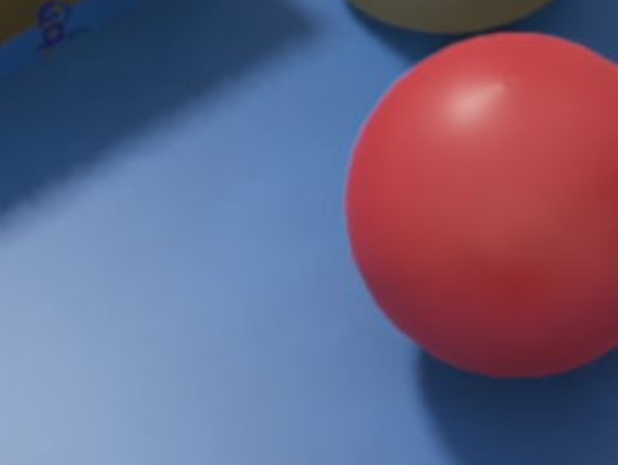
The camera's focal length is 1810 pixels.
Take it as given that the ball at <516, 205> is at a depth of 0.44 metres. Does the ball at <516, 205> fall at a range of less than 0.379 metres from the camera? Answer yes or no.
No.
